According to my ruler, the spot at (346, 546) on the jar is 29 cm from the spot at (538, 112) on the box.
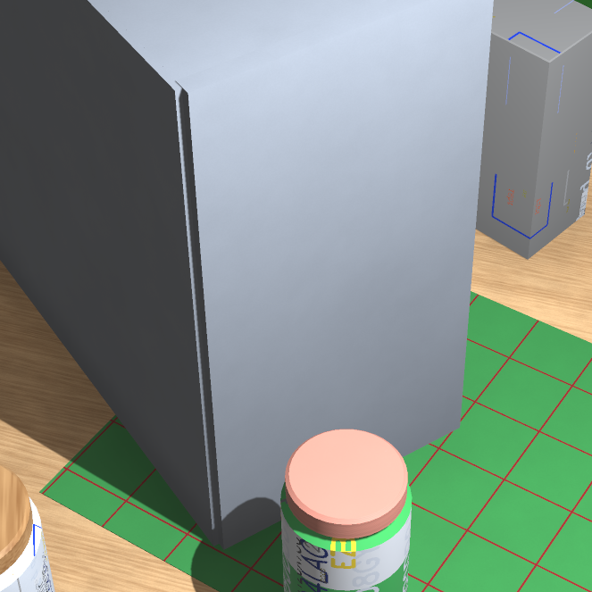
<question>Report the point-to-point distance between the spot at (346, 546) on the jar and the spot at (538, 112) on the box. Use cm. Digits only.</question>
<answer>29</answer>
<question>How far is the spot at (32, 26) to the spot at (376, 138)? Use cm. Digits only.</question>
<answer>16.3</answer>
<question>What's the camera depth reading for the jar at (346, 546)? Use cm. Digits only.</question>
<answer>66.9</answer>
